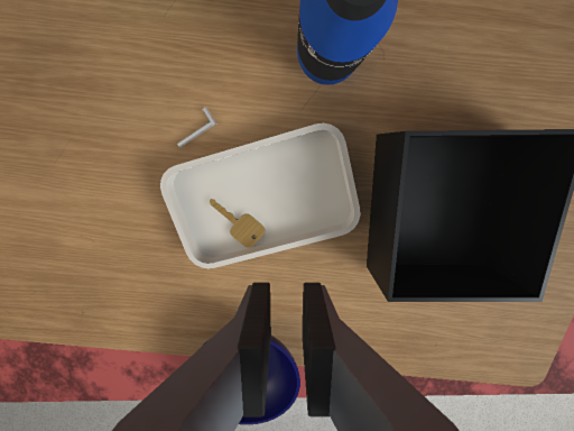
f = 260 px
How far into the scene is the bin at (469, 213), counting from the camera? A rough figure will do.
0.22m.
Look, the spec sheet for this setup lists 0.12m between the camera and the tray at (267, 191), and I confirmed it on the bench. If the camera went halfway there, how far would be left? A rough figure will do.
0.06m.
